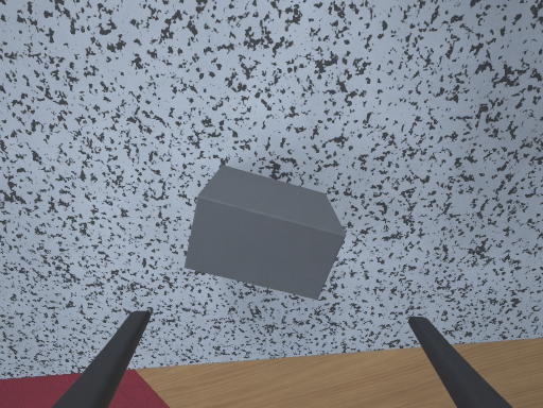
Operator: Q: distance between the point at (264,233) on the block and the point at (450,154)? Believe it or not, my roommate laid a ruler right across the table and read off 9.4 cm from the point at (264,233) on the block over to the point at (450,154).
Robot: 9.4 cm
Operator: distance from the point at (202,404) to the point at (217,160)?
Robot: approximately 17.5 cm
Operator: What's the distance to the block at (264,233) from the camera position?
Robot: approximately 8.8 cm
